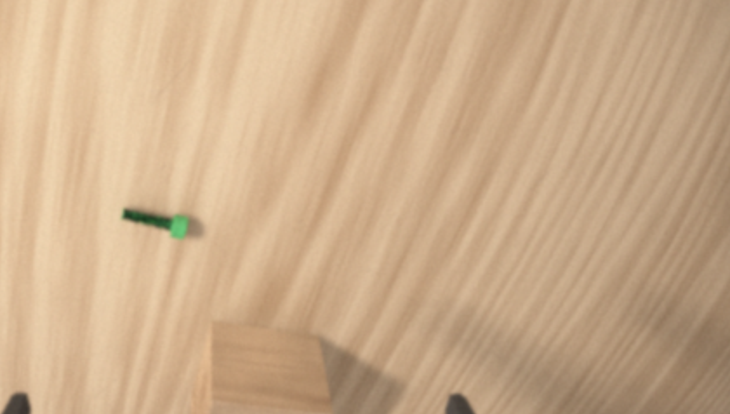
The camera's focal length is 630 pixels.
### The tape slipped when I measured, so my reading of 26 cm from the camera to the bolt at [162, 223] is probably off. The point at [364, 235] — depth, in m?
0.256

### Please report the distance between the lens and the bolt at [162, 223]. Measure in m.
0.227

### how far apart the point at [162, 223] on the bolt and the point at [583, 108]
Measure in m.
0.173

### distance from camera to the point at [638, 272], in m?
0.304

